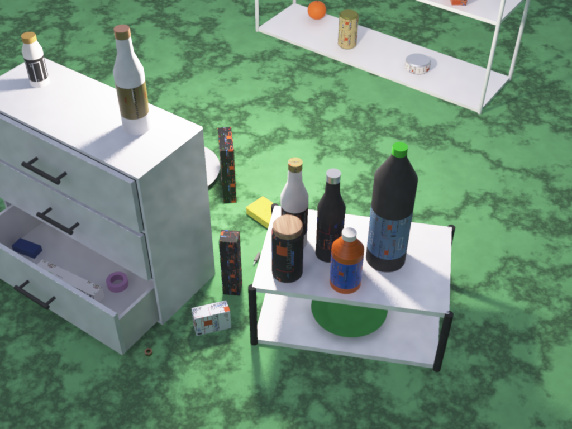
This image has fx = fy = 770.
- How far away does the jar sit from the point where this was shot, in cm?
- Measured from the camera, the jar is 157 centimeters away.
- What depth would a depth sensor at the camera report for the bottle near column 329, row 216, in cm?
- The distance from the camera to the bottle near column 329, row 216 is 160 centimeters.
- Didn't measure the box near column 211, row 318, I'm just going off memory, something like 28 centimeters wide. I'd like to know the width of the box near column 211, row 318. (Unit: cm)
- Measured across, the box near column 211, row 318 comes to 8 centimeters.
